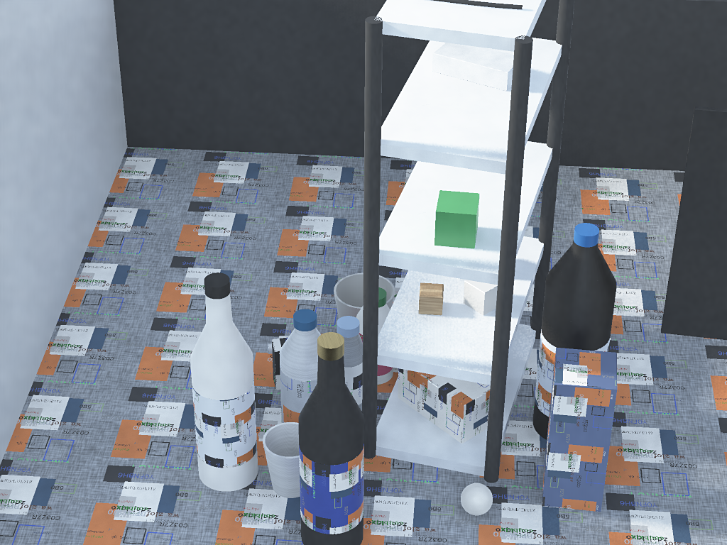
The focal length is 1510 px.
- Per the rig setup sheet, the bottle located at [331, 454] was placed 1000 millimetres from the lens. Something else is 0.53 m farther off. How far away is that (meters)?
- 1.53 m
